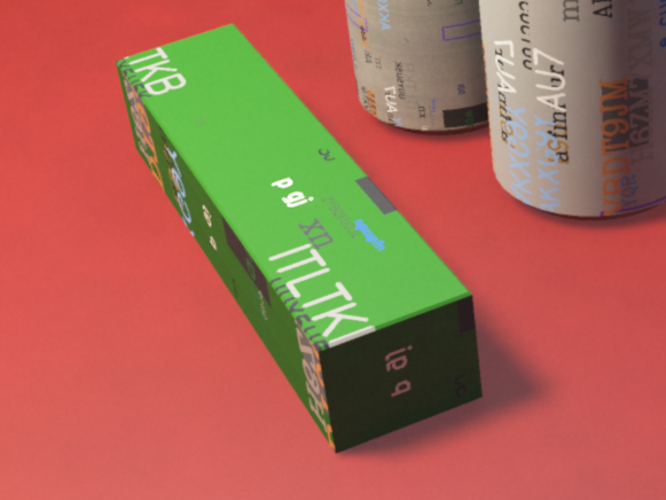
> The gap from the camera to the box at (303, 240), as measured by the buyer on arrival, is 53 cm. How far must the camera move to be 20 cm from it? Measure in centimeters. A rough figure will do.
Going by the figure you gave, it's 33 cm.
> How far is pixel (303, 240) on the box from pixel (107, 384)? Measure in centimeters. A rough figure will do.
It comes to 9 cm.
